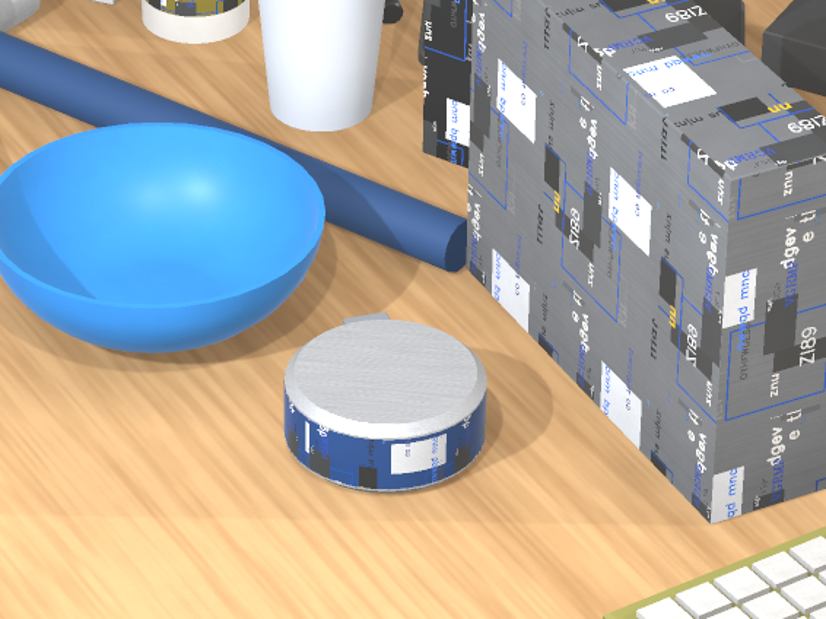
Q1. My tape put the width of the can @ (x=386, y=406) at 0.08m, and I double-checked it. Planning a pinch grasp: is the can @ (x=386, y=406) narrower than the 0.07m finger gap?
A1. No.

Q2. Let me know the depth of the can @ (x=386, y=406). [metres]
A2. 1.84m.

